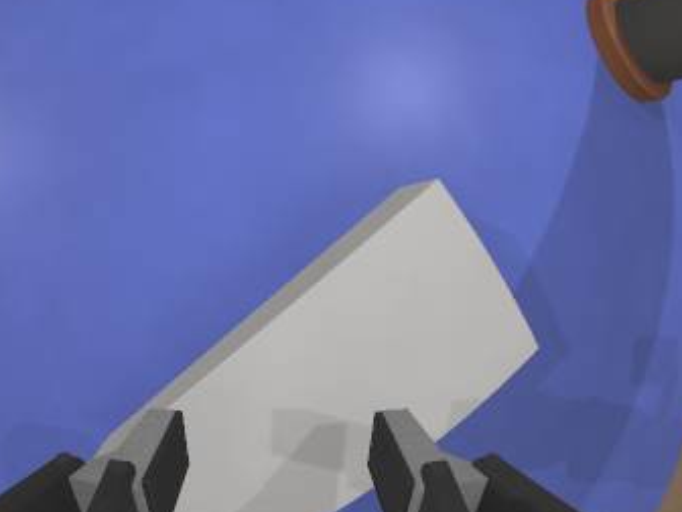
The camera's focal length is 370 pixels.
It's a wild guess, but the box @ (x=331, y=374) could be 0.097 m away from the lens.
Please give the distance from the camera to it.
About 0.13 m.

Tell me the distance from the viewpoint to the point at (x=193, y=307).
Somewhere near 0.162 m.

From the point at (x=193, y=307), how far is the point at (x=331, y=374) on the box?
It's about 0.076 m.

